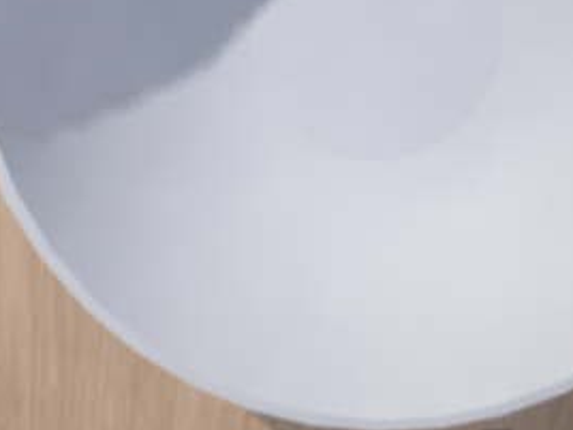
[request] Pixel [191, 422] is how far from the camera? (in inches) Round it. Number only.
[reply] 8
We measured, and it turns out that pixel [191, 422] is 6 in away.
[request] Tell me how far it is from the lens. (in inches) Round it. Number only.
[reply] 6
